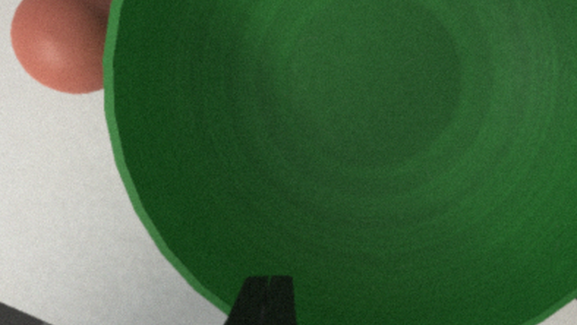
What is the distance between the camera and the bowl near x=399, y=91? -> I'd say 21.5 cm.
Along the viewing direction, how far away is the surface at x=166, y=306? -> The camera is 24.6 cm from the surface at x=166, y=306.
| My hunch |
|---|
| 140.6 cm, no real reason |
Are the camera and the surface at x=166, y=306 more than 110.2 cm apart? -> No.
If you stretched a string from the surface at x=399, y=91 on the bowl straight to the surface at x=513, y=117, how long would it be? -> Somewhere around 5 cm.
